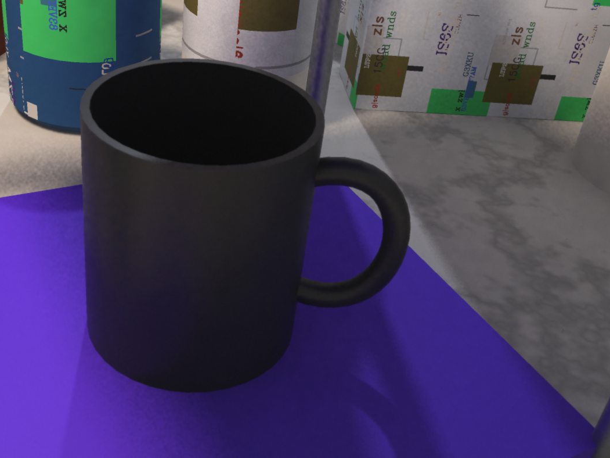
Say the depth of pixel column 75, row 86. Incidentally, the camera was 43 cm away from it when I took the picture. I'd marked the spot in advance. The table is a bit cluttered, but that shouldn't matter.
43 cm
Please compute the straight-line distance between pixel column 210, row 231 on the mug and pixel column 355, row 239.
14 cm
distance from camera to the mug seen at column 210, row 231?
25 cm
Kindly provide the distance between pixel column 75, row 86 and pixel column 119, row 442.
23 cm
